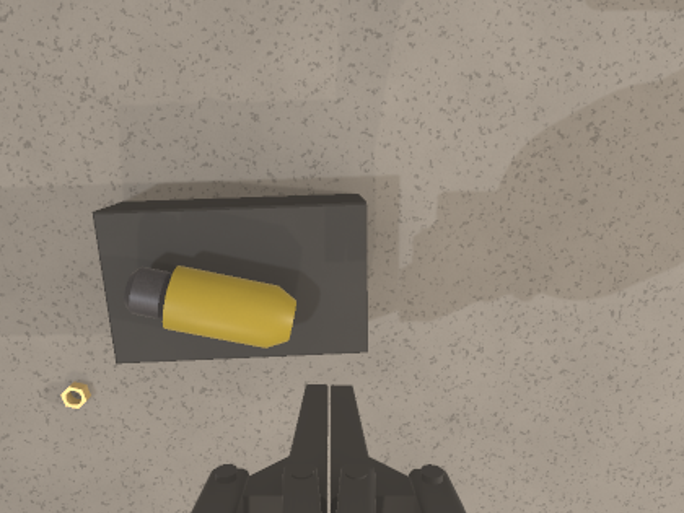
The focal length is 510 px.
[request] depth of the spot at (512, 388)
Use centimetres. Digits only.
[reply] 23.2
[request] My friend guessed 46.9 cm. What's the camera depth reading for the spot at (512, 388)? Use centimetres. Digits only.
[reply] 23.2
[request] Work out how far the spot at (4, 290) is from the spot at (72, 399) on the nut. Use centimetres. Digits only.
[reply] 5.5
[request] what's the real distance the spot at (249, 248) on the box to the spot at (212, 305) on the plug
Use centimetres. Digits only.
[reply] 2.7
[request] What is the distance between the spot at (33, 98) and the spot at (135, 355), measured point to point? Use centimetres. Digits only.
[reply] 10.5
